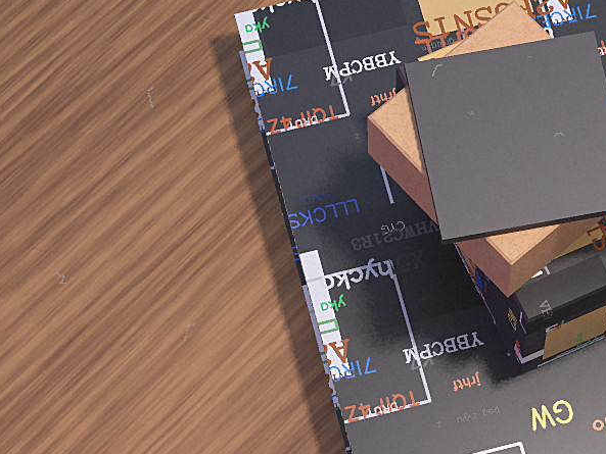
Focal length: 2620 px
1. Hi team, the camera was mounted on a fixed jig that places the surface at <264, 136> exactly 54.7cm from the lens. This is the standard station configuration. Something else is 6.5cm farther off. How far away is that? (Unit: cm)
61.2
